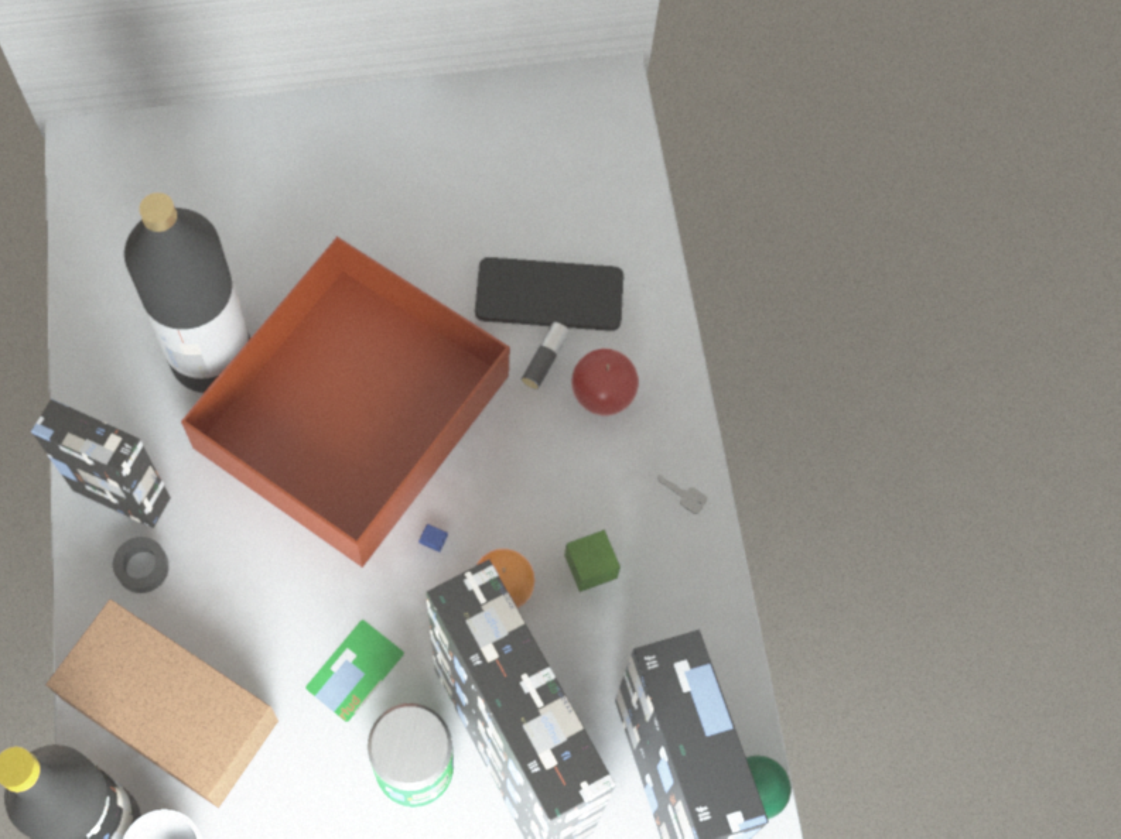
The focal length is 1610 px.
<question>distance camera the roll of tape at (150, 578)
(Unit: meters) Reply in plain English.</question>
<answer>The camera is 1.55 metres from the roll of tape at (150, 578).</answer>
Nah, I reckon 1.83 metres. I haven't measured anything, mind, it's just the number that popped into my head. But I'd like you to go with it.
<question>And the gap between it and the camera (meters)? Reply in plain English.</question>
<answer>Maybe 1.55 metres.</answer>
